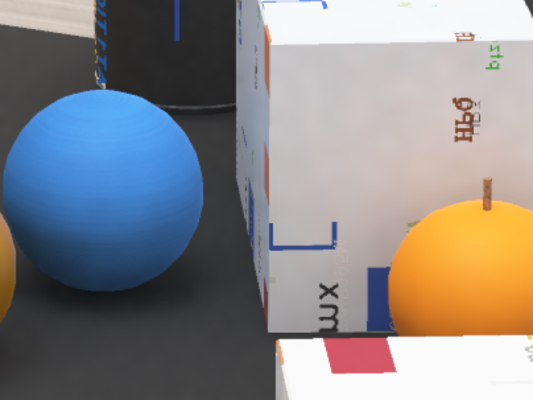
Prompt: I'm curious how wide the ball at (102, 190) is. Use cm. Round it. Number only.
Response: 7

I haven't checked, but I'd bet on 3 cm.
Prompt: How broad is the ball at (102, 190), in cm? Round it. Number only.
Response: 7

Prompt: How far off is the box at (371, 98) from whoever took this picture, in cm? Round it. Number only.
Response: 113

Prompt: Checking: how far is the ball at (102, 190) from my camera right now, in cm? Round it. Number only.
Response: 116

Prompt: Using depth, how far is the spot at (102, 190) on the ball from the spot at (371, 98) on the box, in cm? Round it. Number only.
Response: 9

